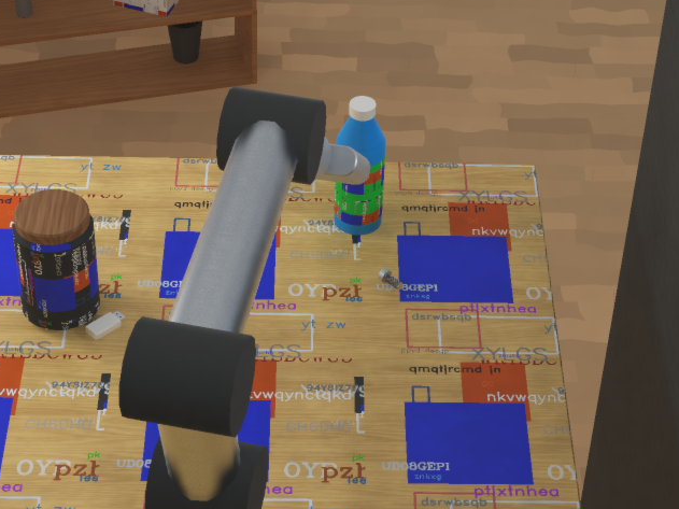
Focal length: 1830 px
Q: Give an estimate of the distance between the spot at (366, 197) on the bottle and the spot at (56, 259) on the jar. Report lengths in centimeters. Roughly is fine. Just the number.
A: 38
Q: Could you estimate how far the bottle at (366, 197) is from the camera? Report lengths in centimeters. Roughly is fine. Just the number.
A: 212
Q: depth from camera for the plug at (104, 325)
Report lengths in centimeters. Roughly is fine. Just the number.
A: 202
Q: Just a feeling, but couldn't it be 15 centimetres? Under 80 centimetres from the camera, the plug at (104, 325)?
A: No.
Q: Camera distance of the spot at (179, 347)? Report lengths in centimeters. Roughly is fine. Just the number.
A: 143
